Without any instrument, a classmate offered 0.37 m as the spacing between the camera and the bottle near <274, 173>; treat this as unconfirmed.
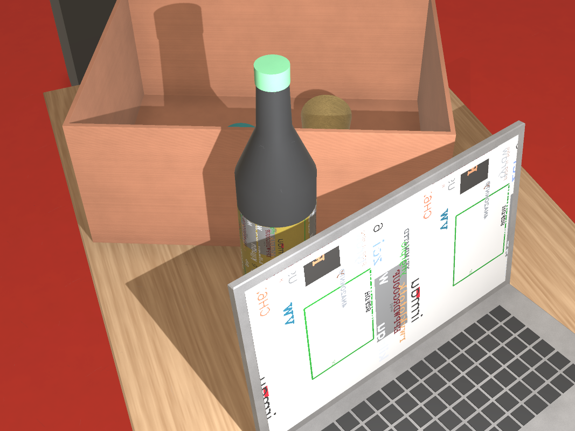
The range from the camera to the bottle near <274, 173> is 0.7 m.
